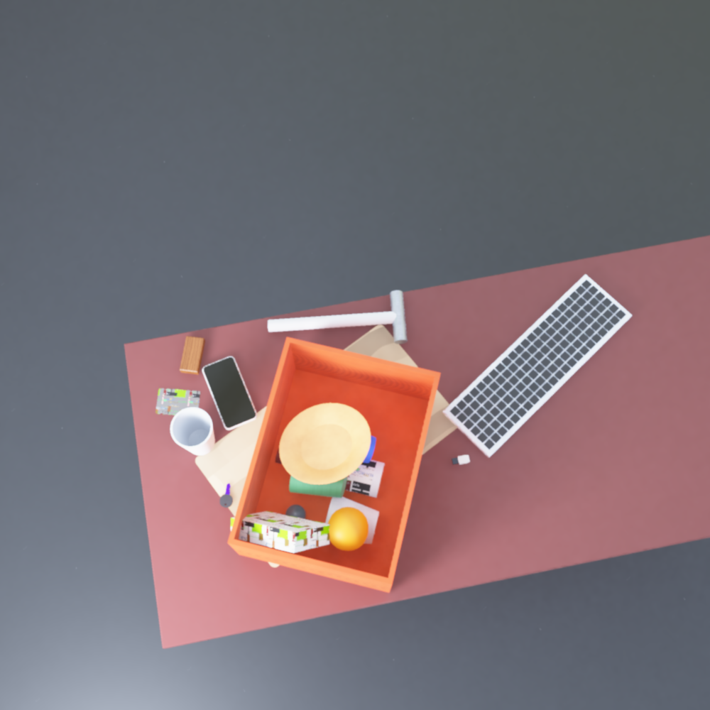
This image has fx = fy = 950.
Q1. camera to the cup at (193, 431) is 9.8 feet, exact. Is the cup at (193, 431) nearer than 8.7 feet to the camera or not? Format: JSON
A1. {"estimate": false}

